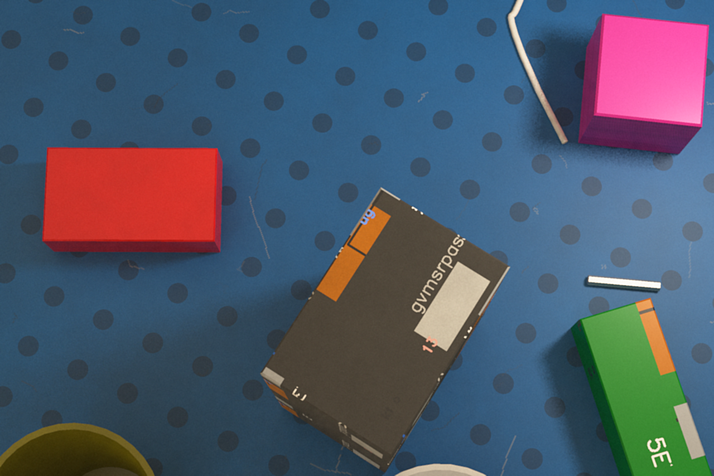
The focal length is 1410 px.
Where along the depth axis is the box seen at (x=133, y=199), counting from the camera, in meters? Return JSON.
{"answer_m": 0.753}

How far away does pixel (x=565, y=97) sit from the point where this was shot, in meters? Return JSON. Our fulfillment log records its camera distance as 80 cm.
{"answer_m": 0.8}

